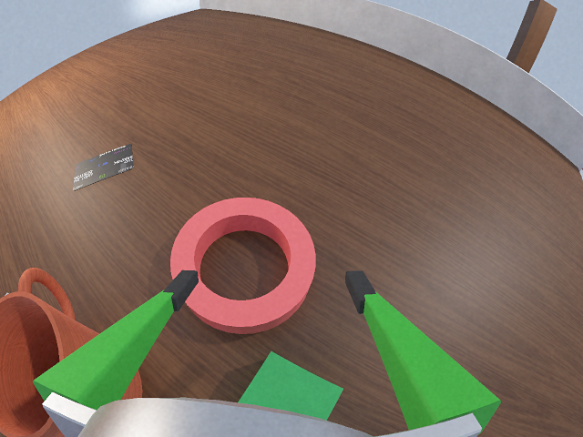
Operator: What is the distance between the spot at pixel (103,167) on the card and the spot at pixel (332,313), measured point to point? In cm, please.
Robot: 31 cm.
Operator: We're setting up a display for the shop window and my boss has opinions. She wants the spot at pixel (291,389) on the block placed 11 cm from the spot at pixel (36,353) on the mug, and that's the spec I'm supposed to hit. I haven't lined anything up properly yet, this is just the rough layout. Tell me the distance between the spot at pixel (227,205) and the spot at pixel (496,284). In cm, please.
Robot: 29 cm.
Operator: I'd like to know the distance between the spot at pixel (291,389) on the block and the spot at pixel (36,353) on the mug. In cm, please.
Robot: 19 cm.
